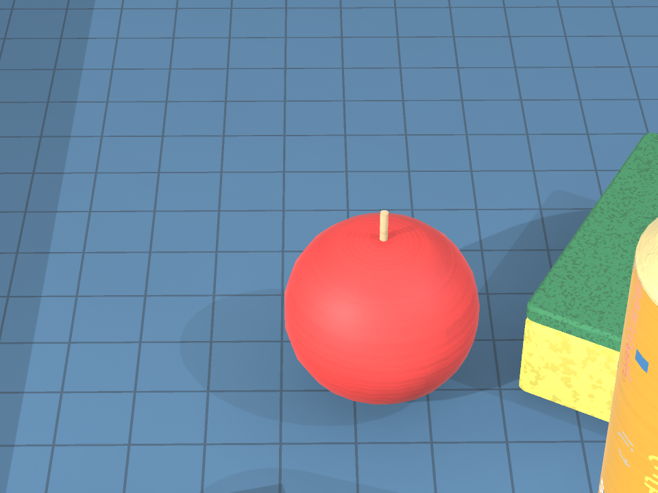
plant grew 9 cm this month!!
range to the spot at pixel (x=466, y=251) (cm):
60
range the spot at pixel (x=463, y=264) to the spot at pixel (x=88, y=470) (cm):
13
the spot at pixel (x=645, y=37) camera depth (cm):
71
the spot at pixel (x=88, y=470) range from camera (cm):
51
